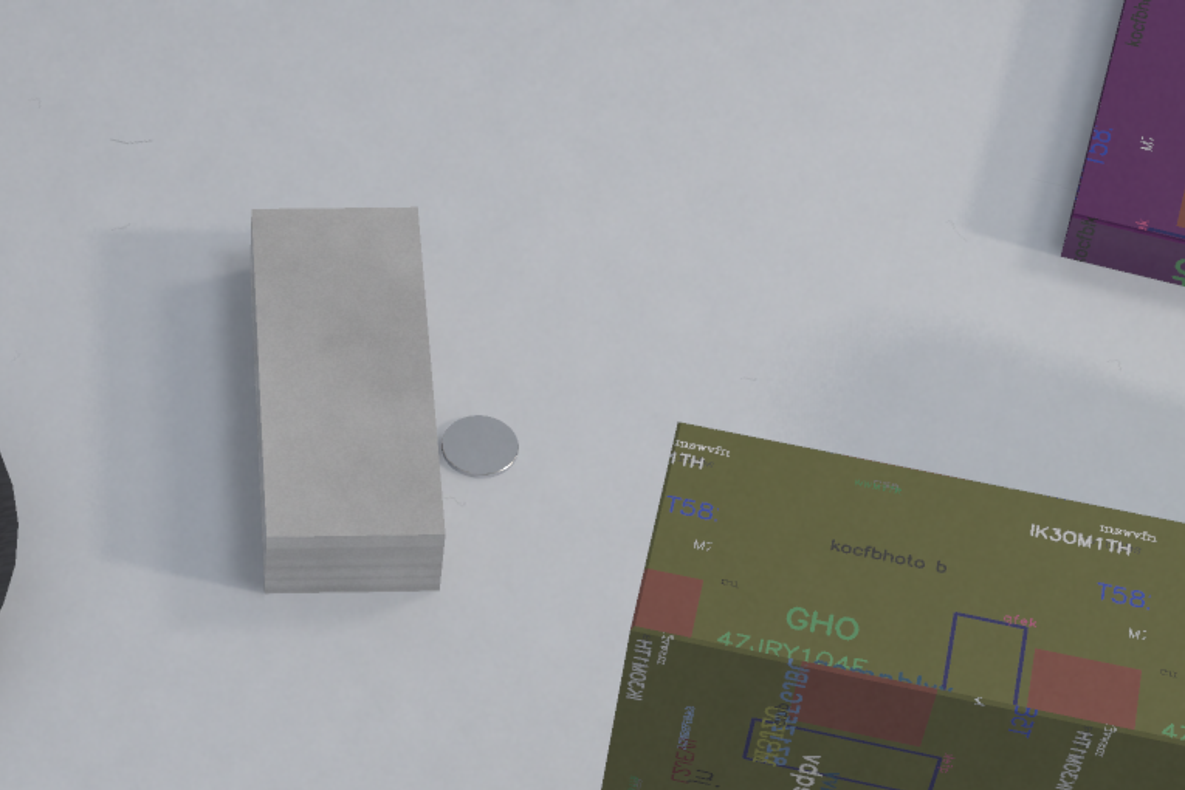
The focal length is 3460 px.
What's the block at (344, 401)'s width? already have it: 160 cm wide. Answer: That 160 cm doesn't fit this picture. I'd estimate 5.1 cm.
